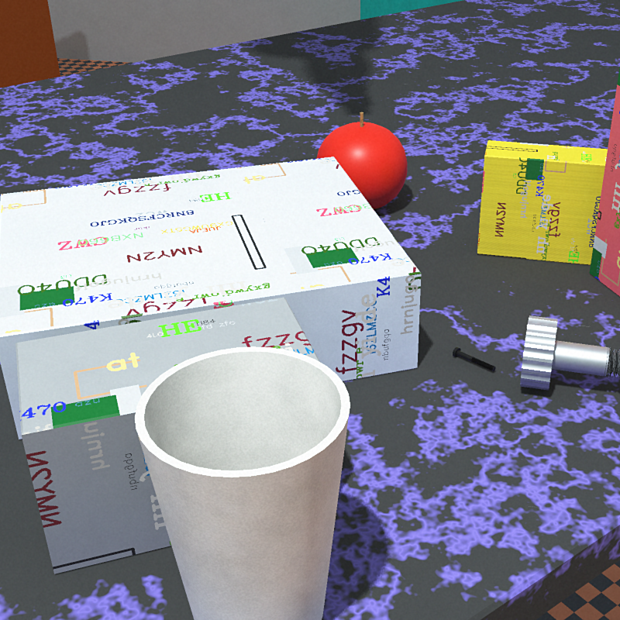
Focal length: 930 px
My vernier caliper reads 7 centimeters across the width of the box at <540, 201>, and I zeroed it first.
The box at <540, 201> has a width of 7 centimeters.
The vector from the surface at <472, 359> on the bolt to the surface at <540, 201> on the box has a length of 13 centimeters.
